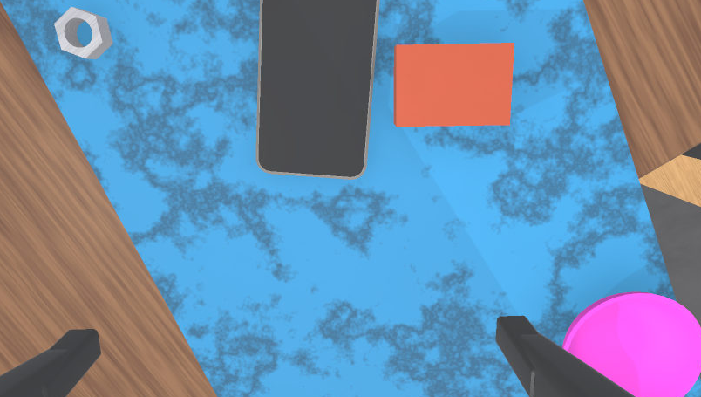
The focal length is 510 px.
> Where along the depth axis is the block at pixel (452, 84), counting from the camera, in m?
~0.292 m.
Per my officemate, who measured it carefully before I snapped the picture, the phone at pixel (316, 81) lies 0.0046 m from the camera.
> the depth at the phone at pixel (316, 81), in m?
That 0.0046 m doesn't fit this picture. I'd estimate 0.309 m.
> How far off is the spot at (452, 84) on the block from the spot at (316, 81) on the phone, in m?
~0.081 m.
